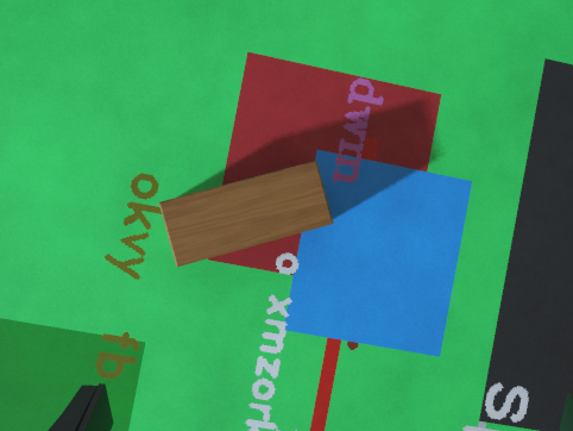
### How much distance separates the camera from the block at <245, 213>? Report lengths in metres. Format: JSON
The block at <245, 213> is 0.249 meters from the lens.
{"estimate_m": 0.249}

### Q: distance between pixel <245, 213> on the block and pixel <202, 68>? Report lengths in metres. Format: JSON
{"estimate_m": 0.066}

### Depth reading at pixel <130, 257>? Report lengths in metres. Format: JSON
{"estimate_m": 0.268}

